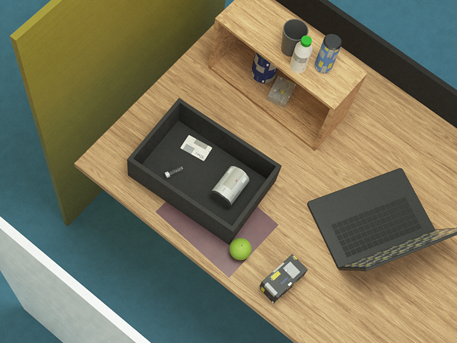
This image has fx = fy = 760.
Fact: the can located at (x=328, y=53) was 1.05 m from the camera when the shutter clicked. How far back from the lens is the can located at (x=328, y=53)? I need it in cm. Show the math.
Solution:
Distance from the camera = 105.0 cm, as given
Answer: 105.0 cm
